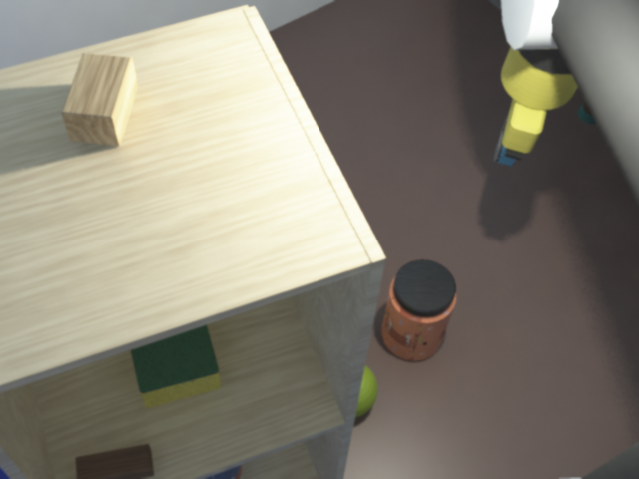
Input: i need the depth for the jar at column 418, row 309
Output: The distance between the lens and the jar at column 418, row 309 is 0.945 m.
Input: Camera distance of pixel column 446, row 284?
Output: The range from the camera to pixel column 446, row 284 is 0.964 m.
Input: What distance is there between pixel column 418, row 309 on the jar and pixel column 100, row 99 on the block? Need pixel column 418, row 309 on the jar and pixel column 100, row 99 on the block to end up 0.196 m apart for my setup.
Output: A string stretched from pixel column 418, row 309 on the jar to pixel column 100, row 99 on the block would measure 0.513 m.
